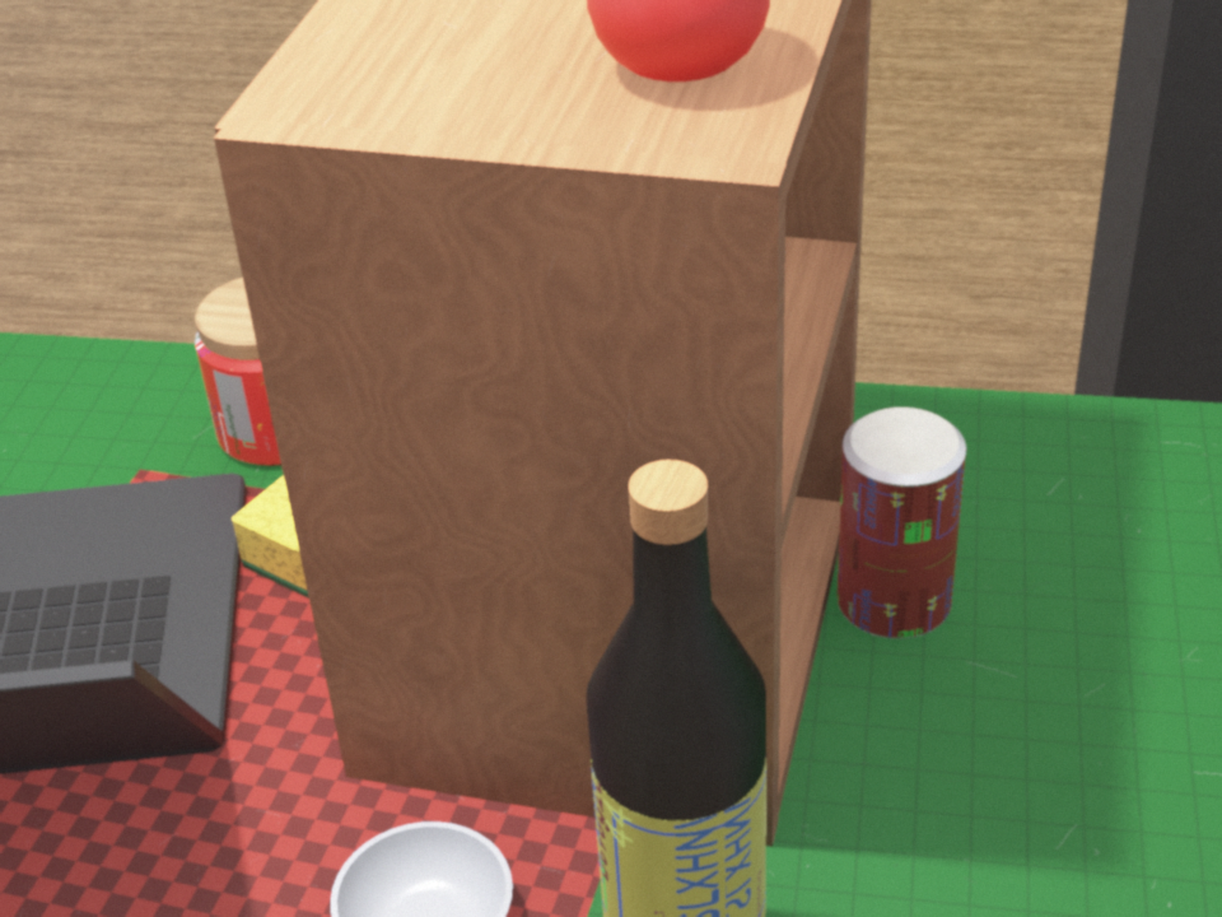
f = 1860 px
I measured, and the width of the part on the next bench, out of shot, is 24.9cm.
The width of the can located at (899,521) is 6.4cm.
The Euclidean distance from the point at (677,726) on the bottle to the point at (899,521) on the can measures 29.3cm.
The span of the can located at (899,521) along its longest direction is 13.3cm.
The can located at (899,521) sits 100.3cm from the camera.
